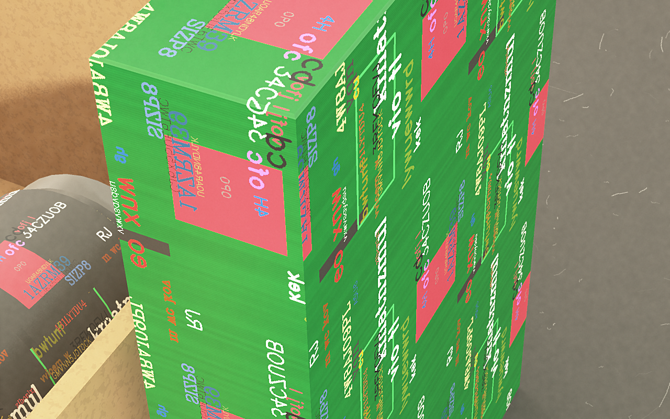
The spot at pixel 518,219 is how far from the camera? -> 20.5 inches
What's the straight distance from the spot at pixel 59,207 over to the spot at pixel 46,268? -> 1.2 inches
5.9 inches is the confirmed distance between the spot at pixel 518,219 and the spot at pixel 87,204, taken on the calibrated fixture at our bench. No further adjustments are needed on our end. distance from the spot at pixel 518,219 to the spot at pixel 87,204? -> 5.9 inches
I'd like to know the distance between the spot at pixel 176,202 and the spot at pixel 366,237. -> 2.1 inches
